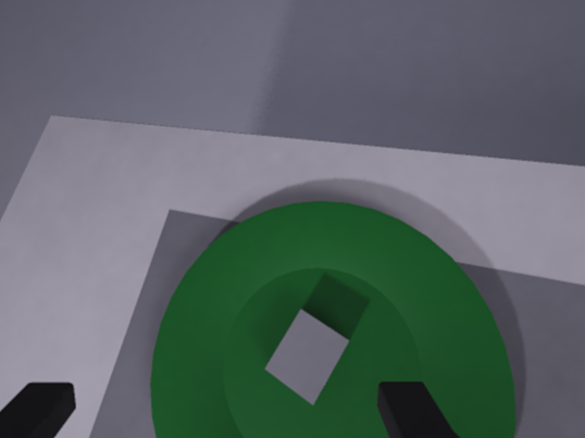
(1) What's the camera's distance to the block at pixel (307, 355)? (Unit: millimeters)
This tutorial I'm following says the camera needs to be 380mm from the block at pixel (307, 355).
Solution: around 244mm
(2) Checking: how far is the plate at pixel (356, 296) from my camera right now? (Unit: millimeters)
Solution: around 271mm
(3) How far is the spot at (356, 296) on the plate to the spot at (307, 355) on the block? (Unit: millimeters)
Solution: around 58mm
